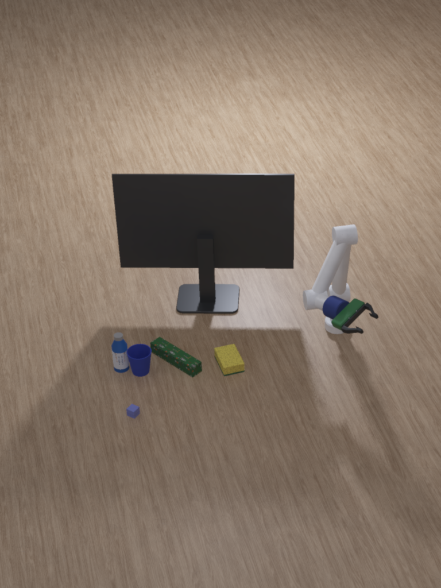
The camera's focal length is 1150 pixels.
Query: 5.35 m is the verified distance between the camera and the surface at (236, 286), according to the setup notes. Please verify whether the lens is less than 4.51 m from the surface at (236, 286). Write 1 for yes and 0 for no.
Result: 0
